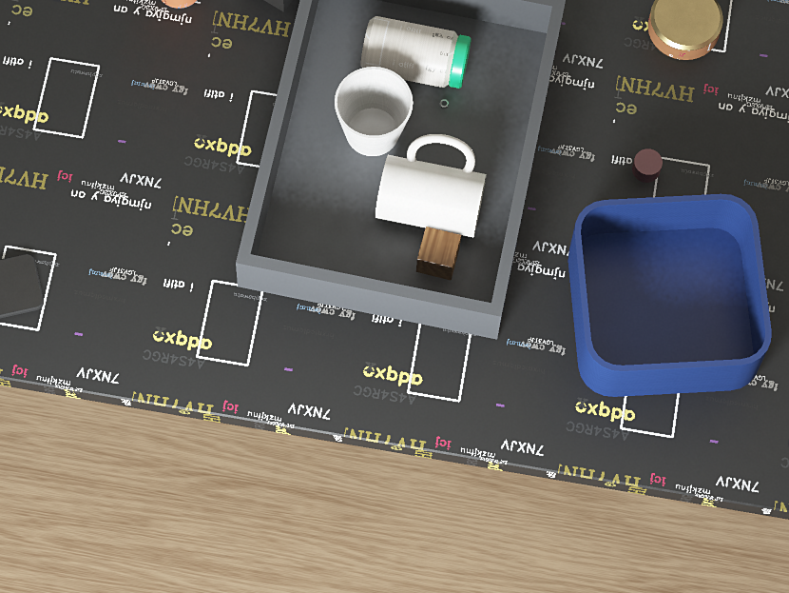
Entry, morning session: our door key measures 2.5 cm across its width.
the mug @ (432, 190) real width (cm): 11
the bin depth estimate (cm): 309
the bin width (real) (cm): 21
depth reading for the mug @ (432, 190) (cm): 306
